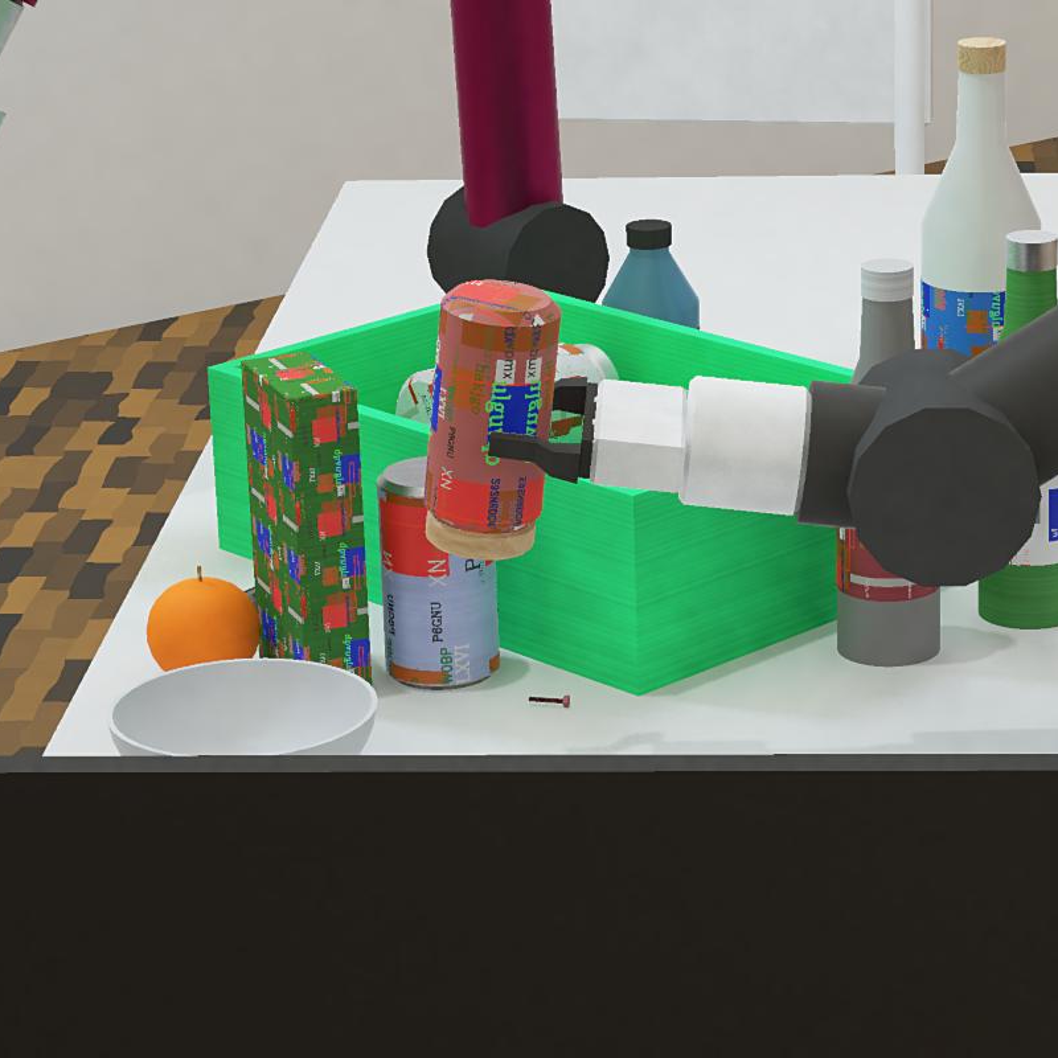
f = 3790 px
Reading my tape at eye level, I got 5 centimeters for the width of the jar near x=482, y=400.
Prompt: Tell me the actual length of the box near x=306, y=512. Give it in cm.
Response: It's 14 centimeters long.

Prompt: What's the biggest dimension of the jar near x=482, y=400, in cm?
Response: 12 centimeters end to end.

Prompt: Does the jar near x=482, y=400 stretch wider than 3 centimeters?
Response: Yes

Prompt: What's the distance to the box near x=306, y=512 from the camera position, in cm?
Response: It's 174 centimeters away.

